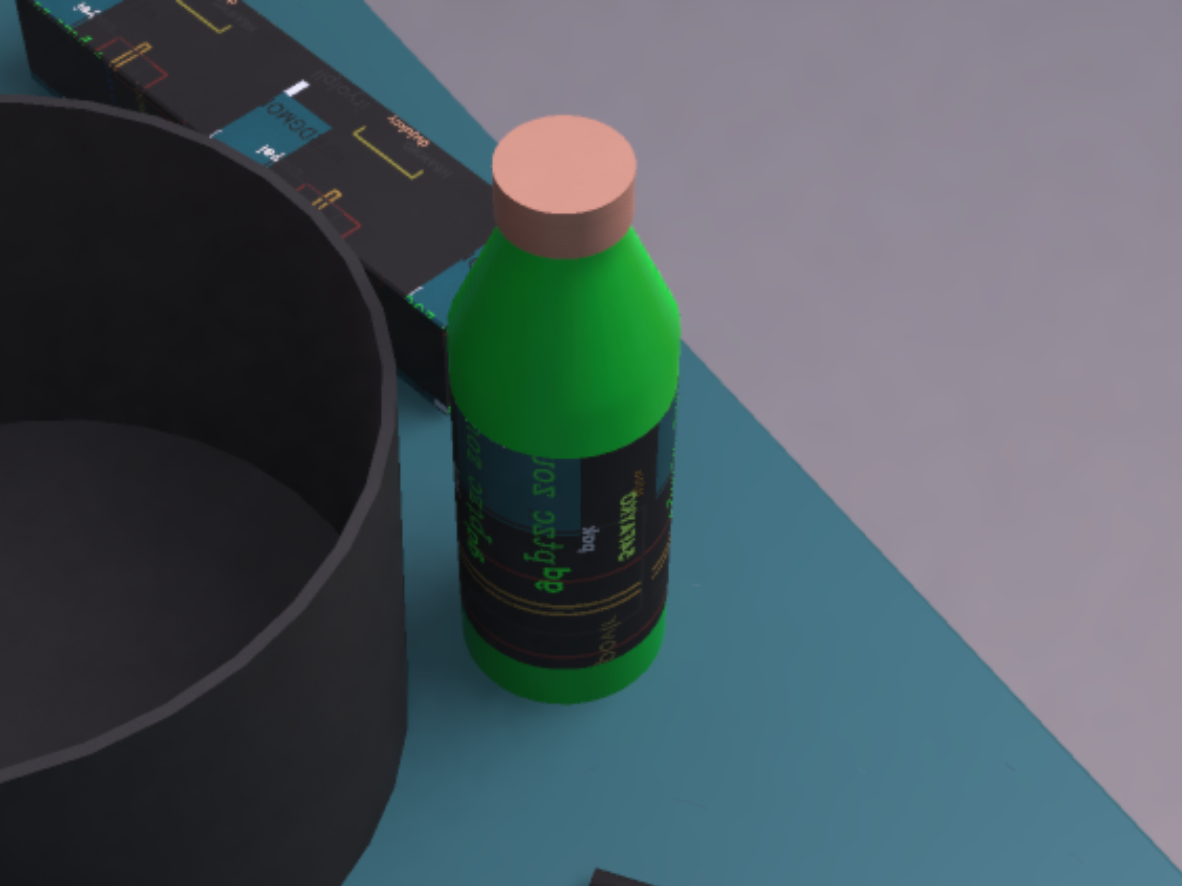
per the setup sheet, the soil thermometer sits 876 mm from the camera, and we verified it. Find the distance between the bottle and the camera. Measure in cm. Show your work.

Physical size ≈ 5.0 cm
Endpoints: (451, 409), (675, 409)
Size in pixels = 675 − 451 = 224 px
Focal length ≈ 2510 px
Depth = focal length × physical size ÷ size in pixels = 2510 × 5.0 ÷ 224 = 56.0 cm
